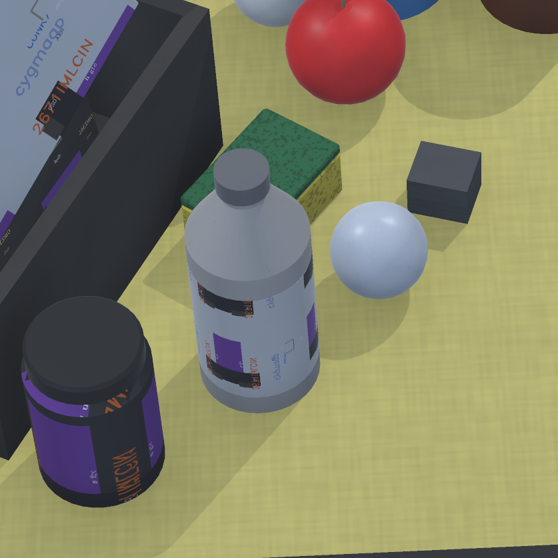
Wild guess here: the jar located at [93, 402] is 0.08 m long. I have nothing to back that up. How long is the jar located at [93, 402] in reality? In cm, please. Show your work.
Distance from the camera ≈ 179.7 cm
Edge pixels: (75, 297), (110, 506)
Apparent span = √((110 - 75)² + (506 - 297)²) = 212 px
Focal length ≈ 3270 px
True span = distance from the camera × apparent span / focal length = 179.7 × 212 / 3270 = 11.7 cm
